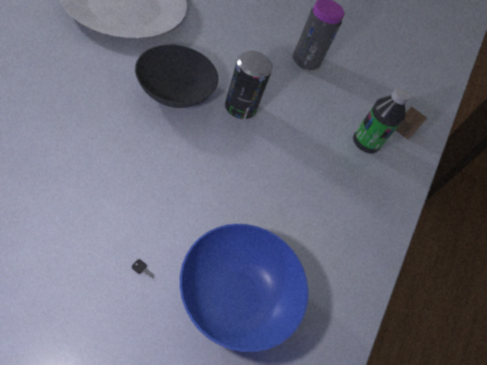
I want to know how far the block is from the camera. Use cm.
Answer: About 91.4 centimetres.
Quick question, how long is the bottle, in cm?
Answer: About 14.7 centimetres.
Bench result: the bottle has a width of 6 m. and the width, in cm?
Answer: It looks closer to 6 centimetres, so I'd double-check that 6 m.
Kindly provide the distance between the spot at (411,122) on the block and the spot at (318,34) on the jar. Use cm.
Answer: About 26.9 centimetres.
